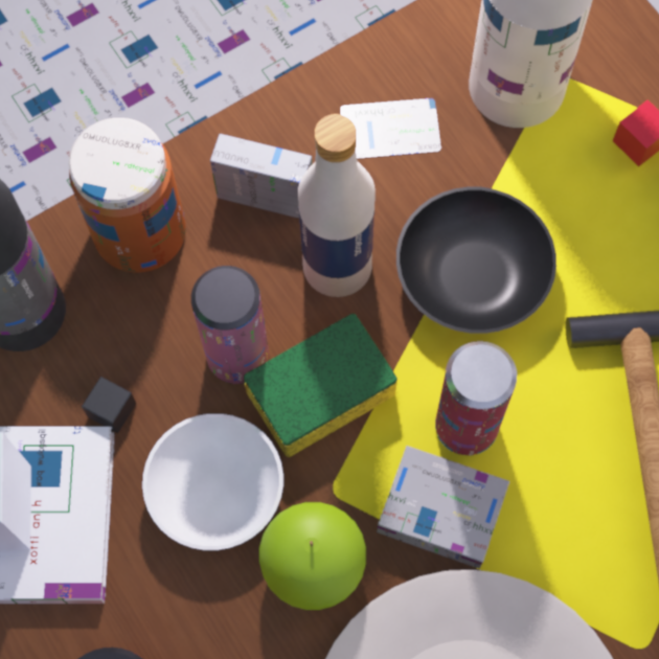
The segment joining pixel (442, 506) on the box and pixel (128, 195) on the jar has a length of 34.9 cm.
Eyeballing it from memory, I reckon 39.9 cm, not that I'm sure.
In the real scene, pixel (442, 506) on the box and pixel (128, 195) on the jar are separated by 34.9 cm, point to point.
